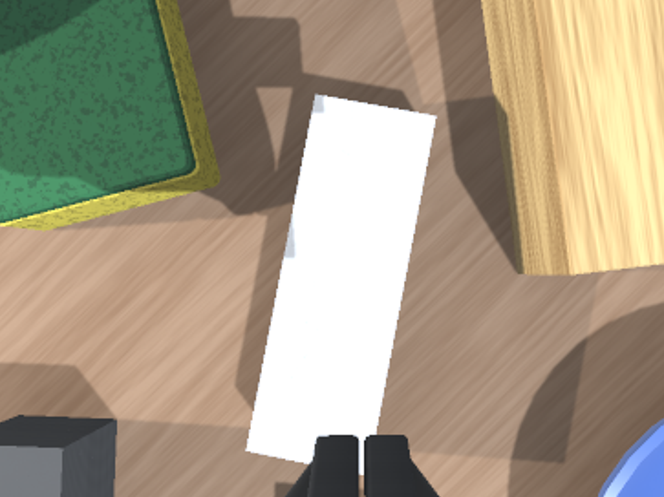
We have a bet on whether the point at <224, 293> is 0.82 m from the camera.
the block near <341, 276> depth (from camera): 0.17 m
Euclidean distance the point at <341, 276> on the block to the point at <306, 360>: 0.03 m
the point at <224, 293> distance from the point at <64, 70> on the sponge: 0.08 m
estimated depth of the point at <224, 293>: 0.2 m
